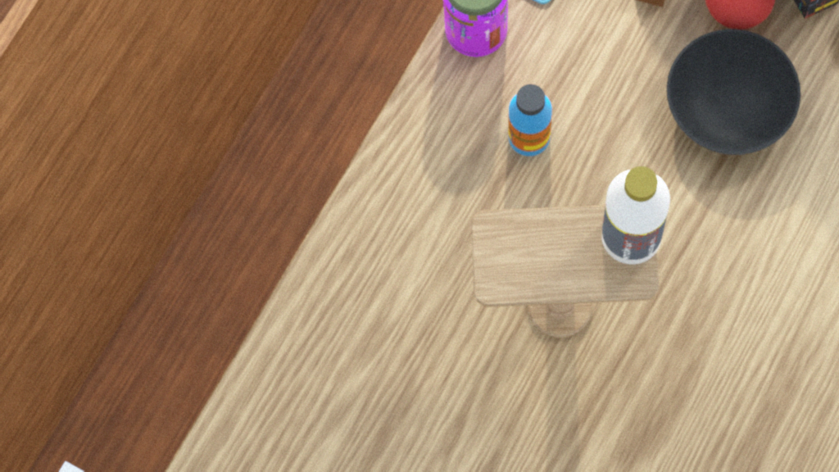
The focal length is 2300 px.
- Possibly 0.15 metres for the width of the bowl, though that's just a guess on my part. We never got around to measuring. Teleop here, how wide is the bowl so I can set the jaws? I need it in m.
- For the bowl, the width is 0.14 metres.
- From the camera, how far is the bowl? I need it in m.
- Measured from the camera, the bowl is 2.5 metres away.
